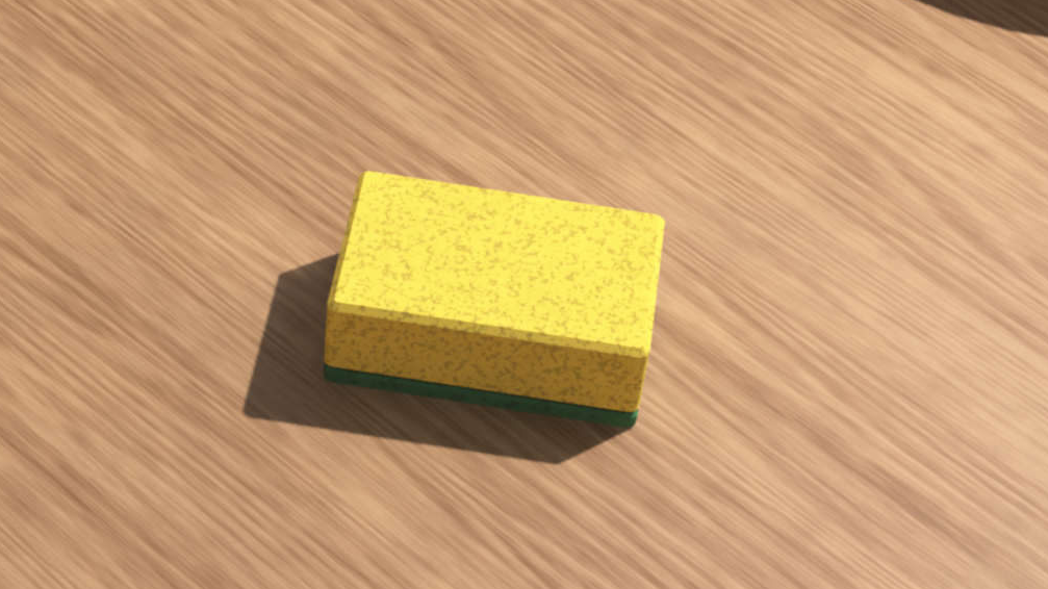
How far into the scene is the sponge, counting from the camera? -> Around 74.6cm.
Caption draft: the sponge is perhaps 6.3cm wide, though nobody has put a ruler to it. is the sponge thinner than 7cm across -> No.
